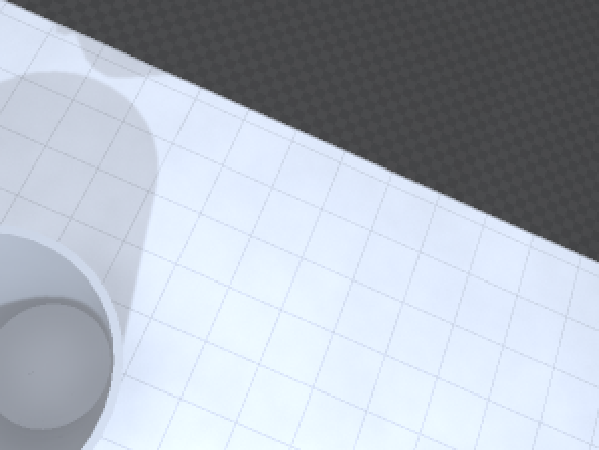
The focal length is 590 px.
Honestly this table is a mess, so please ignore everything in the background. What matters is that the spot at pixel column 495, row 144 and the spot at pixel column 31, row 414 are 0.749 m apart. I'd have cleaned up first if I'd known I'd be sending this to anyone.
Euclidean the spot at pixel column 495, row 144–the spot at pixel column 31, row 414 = 0.749 m
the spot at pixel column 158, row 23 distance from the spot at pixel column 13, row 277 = 0.679 m
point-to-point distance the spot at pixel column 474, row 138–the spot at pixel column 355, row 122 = 0.17 m
